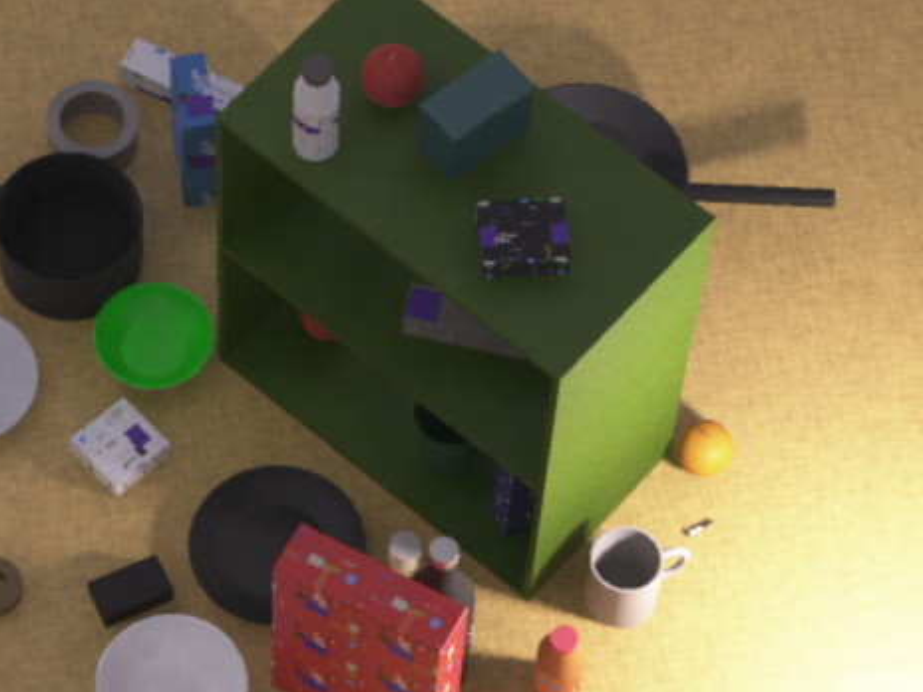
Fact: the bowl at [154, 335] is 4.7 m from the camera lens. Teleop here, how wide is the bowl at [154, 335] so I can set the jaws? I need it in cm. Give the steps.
Distance = 470.0 cm, as given
Edge pixels: (94, 336), (213, 336)
Size in the image = 213 - 94 = 119 px
Focal length: about 4210 px
Physical size = distance * size in the image / focal length = 470.0 * 119 / 4210 = 13.3 cm
